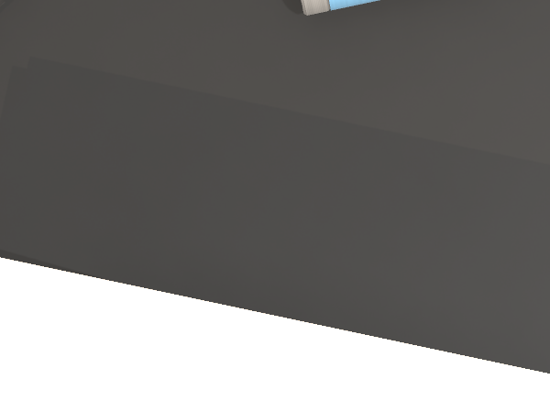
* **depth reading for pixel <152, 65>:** 87.5 centimeters.
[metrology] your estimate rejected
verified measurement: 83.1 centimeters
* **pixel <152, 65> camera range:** 83.1 centimeters.
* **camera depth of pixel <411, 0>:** 82.9 centimeters.
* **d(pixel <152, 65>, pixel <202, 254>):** 7.2 centimeters.
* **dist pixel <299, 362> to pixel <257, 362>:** 0.7 centimeters.
